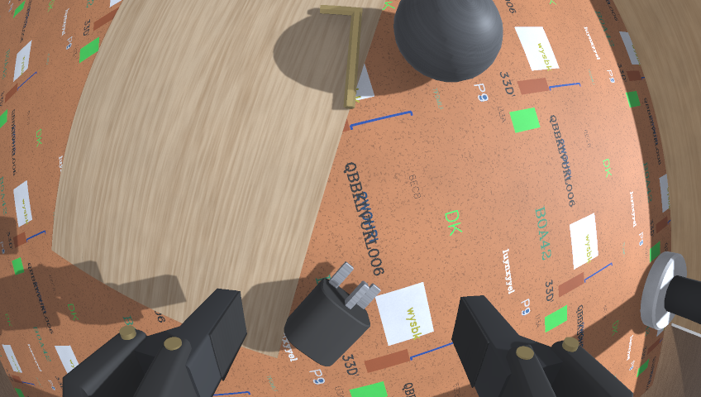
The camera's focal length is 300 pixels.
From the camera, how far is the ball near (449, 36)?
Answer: About 13.2cm.
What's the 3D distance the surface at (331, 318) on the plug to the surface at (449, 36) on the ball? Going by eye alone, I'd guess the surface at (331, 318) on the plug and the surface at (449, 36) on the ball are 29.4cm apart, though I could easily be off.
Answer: About 15.8cm, straight-line.
